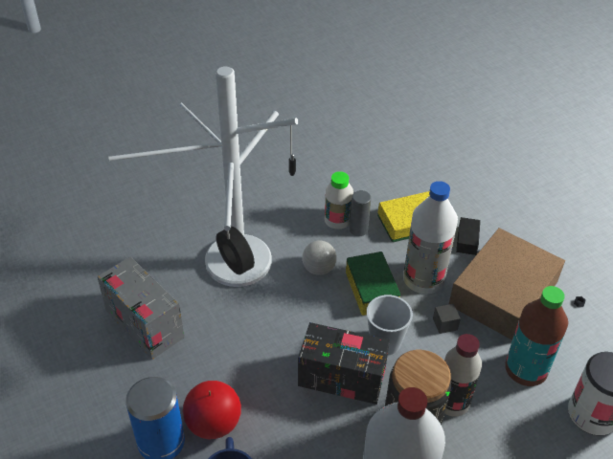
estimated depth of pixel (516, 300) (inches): 51
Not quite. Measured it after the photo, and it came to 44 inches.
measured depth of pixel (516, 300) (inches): 44
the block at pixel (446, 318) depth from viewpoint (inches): 44
